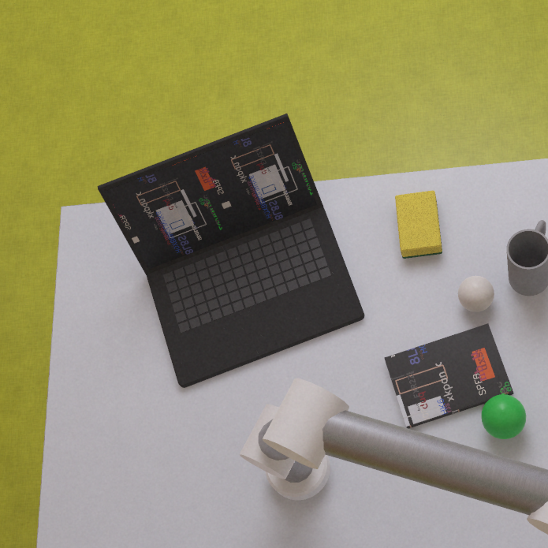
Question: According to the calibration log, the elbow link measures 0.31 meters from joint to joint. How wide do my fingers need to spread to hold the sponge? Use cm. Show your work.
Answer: Distance from the camera ≈ 187.3 cm
Opposite edges: (398, 226), (439, 222)
Size in pixels = √((439 − 398)² + (226 − 222)²) = 41 px
Focal length ≈ 1160 px
Real size = distance from the camera × size in pixels / focal length = 187.3 × 41 / 1160 = 6.6 cm
